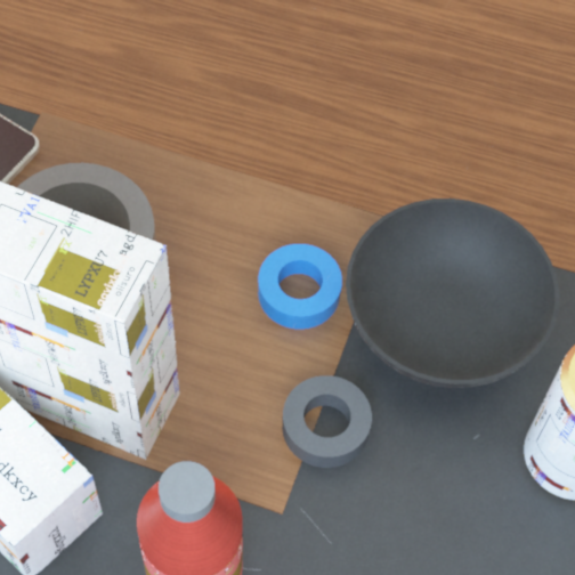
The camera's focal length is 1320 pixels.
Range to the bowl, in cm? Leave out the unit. 94.9
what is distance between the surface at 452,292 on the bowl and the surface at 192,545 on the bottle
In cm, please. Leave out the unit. 32.2
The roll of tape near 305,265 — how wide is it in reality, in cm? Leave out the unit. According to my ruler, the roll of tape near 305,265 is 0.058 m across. 5.8
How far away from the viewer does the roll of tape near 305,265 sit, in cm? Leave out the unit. 94.8
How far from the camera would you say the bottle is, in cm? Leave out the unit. 72.4
